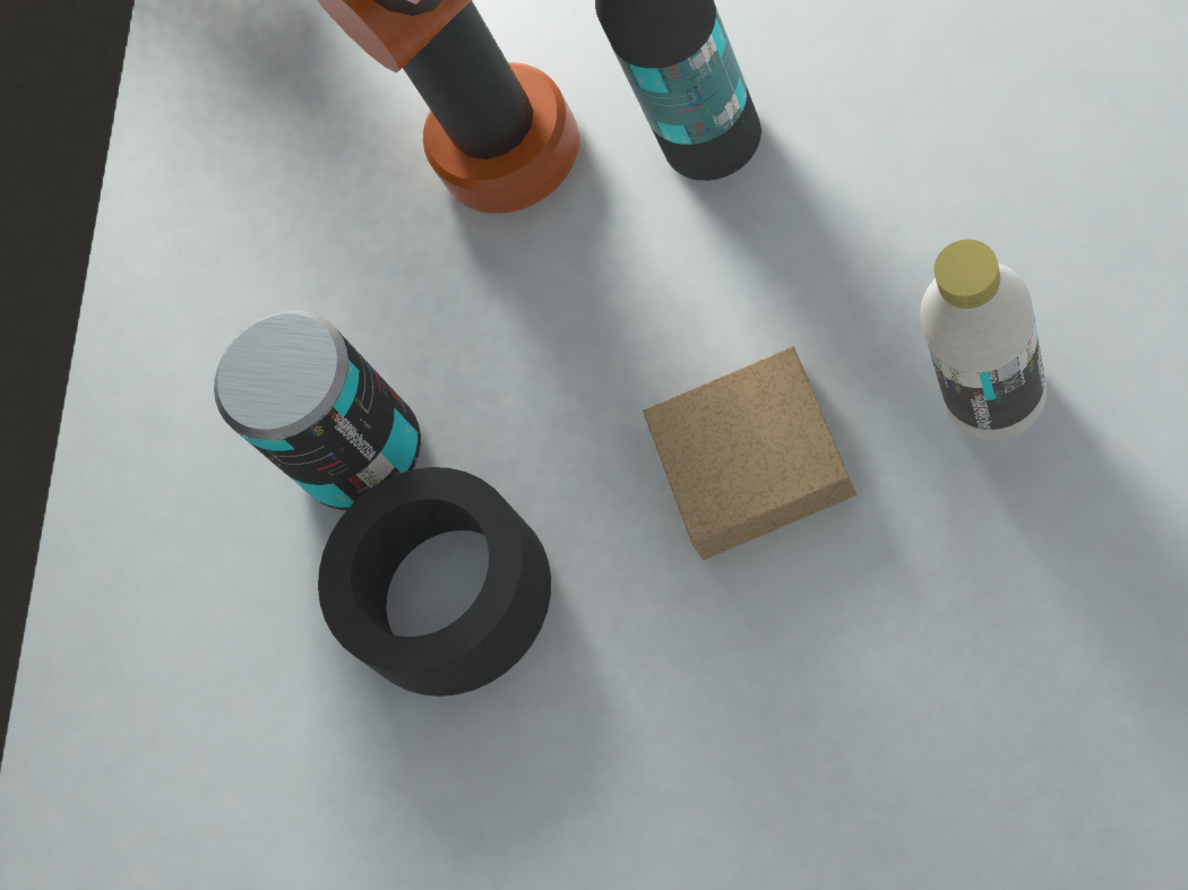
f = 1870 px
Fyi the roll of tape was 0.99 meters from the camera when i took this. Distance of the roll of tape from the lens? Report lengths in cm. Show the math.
Depth = 99.0 cm (as stated)
Answer: 99.0 cm
